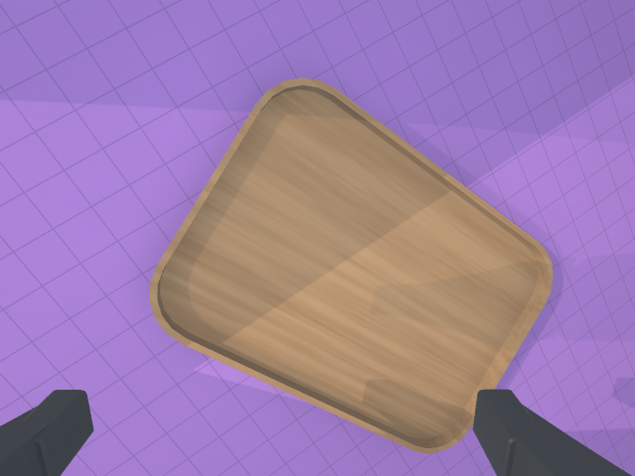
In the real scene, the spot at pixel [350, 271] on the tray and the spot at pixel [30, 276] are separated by 142 millimeters, point to point.
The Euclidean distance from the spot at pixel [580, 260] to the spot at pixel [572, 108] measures 90 millimeters.
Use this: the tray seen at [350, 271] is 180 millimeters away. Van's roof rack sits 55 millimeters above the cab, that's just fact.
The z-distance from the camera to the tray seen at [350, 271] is 180 millimeters.
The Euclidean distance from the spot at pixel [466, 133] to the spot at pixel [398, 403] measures 140 millimeters.
